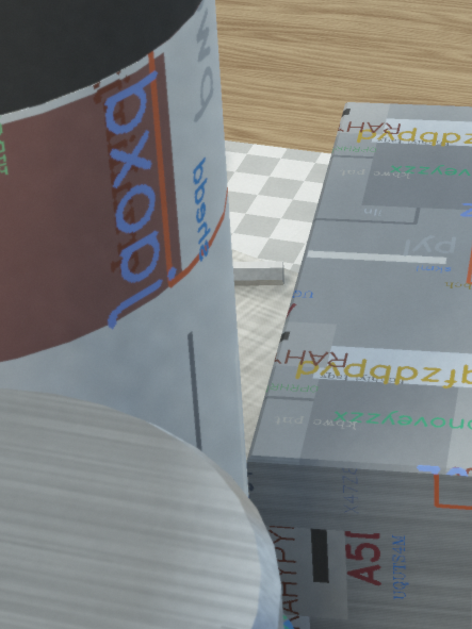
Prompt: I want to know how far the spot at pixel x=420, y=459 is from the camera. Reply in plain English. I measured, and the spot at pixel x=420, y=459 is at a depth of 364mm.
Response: In camera coordinates, the spot at pixel x=420, y=459 has a depth of 364mm.

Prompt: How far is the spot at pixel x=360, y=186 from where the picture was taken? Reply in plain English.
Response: The depth at the spot at pixel x=360, y=186 is 437mm.

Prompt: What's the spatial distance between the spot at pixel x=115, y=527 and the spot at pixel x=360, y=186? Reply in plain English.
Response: The vector from the spot at pixel x=115, y=527 to the spot at pixel x=360, y=186 has a length of 210mm.

